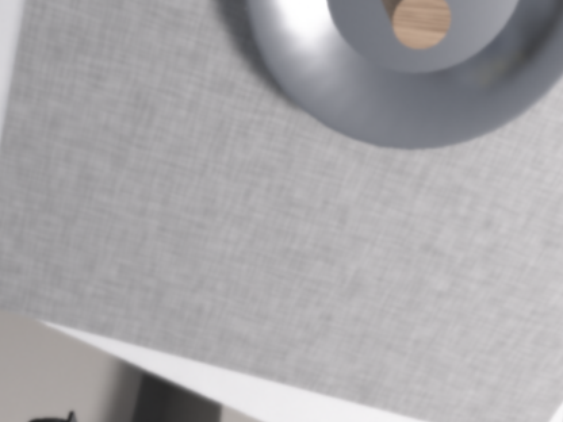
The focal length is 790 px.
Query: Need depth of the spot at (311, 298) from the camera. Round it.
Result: 0.49 meters
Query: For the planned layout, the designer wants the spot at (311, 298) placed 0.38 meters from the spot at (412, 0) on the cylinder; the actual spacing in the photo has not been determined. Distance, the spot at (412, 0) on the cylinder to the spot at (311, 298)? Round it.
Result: 0.22 meters
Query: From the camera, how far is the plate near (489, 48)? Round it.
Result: 0.41 meters
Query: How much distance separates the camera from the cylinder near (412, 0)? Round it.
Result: 0.32 meters
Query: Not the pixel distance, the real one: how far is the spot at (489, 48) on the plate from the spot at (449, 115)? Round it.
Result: 0.04 meters
